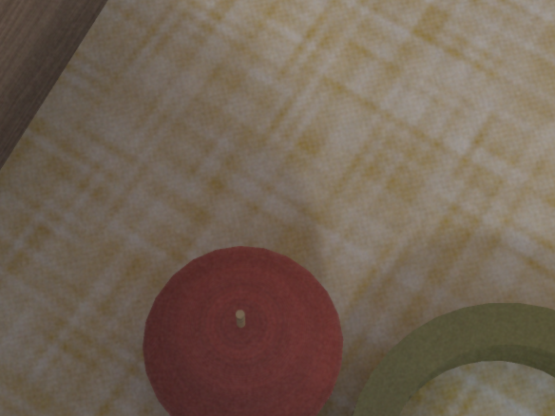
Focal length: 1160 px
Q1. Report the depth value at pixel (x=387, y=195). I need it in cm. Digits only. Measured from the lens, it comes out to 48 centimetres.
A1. 48

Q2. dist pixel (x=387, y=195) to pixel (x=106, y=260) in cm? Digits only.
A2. 11.8

